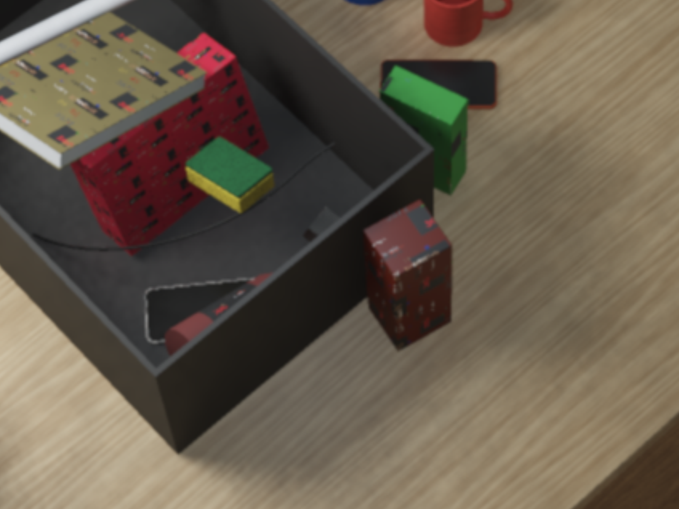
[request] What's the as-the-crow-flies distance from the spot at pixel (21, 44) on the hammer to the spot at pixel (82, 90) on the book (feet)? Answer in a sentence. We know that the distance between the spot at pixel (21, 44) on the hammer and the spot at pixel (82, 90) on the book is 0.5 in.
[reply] It looks closer to 0.5 ft, so I'd double-check that 0.5 in.
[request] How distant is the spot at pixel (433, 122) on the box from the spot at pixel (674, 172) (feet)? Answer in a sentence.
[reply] The distance is about 1.1 ft.
